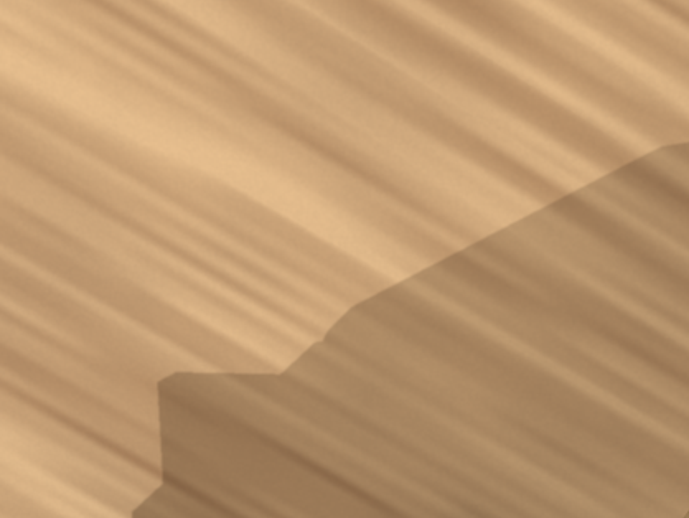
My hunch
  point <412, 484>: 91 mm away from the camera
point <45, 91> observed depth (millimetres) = 122
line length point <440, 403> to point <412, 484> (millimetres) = 15
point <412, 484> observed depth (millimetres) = 128
